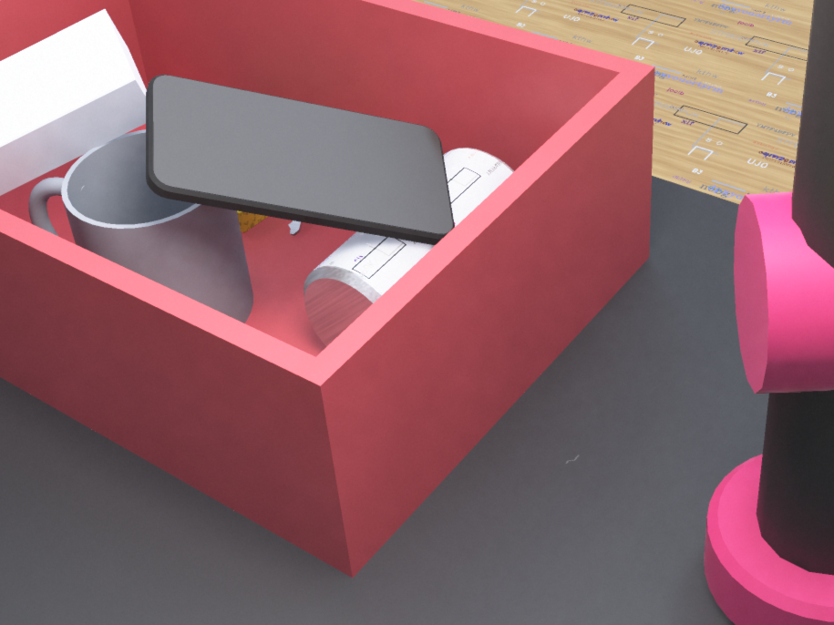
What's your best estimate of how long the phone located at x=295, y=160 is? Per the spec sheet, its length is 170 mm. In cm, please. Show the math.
Physical size = 17.0 cm (as stated)
So the length is 17.0 cm.
